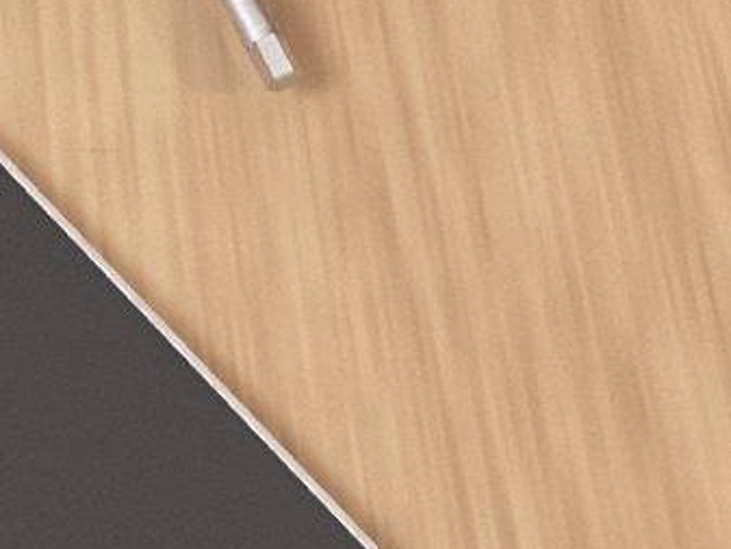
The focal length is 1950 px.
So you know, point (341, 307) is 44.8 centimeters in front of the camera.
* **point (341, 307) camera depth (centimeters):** 44.8
